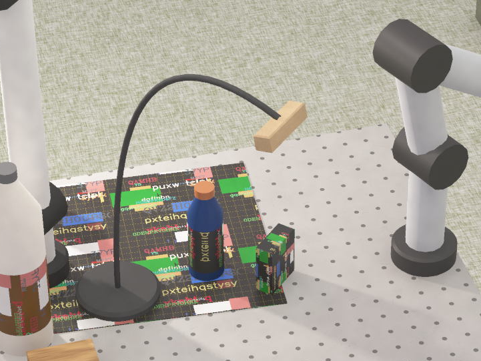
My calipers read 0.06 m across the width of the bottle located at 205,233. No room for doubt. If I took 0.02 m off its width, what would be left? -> 0.04 m
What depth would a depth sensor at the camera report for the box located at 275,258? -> 3.38 m
